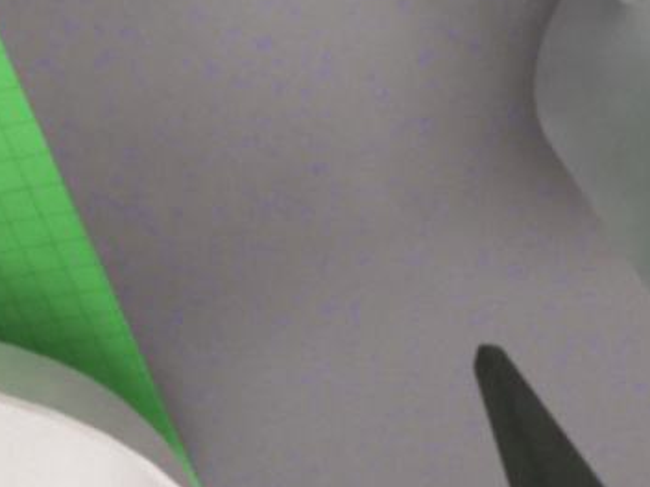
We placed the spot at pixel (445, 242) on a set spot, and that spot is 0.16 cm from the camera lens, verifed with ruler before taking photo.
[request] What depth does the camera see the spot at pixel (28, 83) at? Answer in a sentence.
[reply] That's 15.5 cm.
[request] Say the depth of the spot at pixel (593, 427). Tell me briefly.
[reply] 24.4 cm, roughly.
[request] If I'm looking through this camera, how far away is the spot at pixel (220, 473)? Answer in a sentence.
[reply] It's roughly 24.7 cm from the lens.
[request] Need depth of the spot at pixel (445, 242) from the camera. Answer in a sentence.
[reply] Roughly 19.3 cm. The 0.16 cm figure must have the wrong number or unit.
